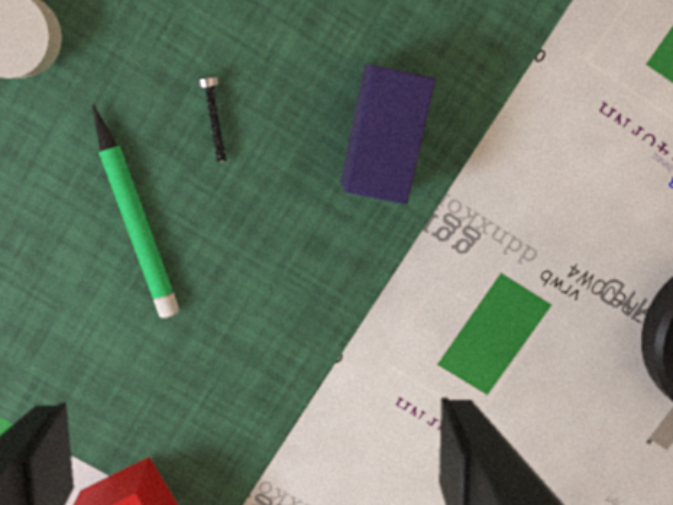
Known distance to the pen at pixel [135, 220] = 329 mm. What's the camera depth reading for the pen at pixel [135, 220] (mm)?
329 mm
